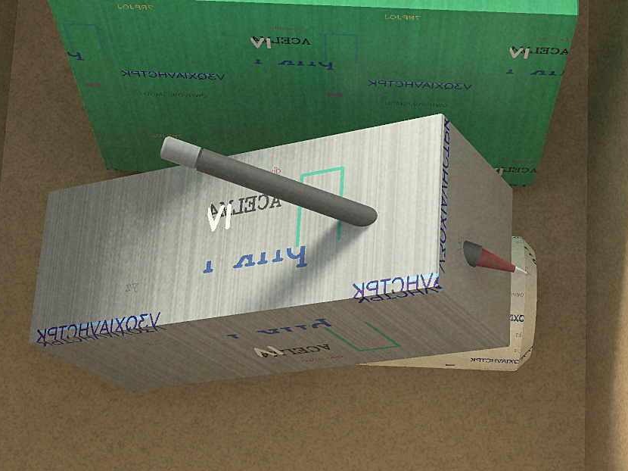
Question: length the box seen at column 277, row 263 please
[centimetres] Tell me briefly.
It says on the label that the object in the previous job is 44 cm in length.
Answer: About 20.2 cm, I think.

